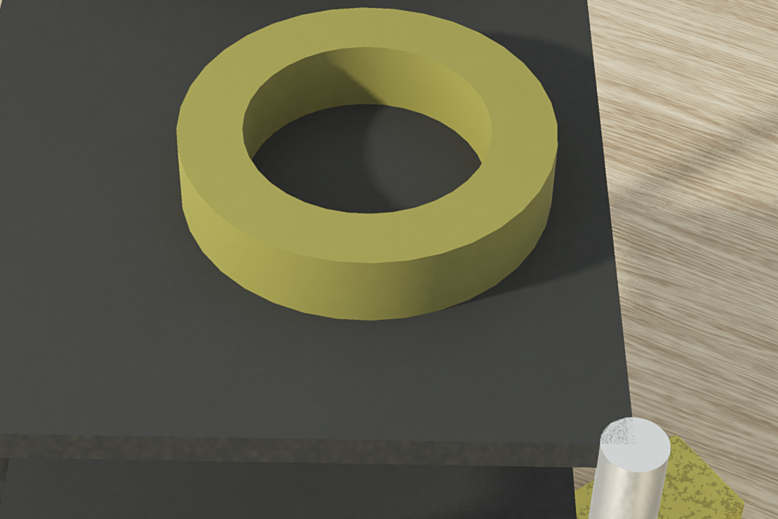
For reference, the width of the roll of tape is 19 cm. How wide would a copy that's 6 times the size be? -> 114 cm
